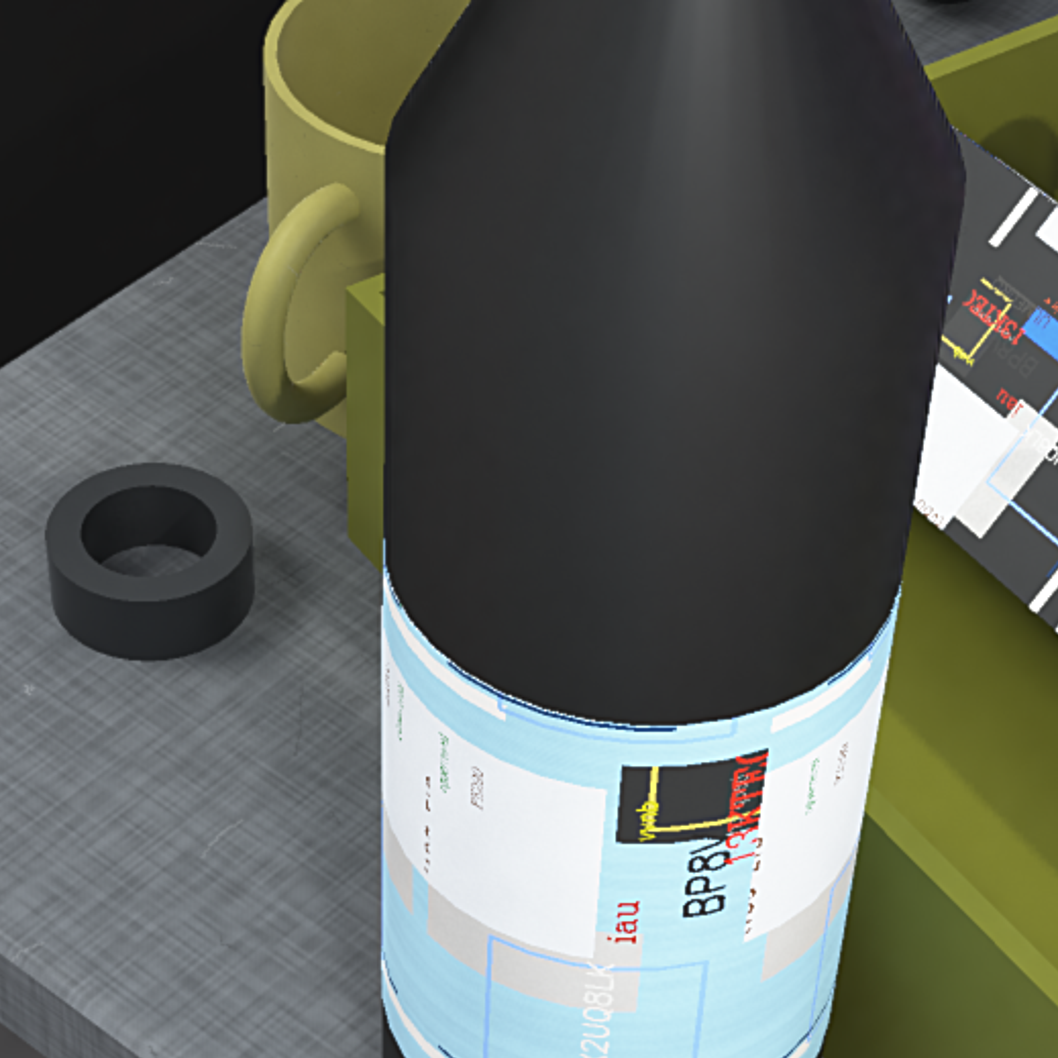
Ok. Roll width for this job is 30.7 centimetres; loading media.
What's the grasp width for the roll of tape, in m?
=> I'd say 0.048 meters.
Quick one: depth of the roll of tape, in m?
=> Approximately 0.731 meters.
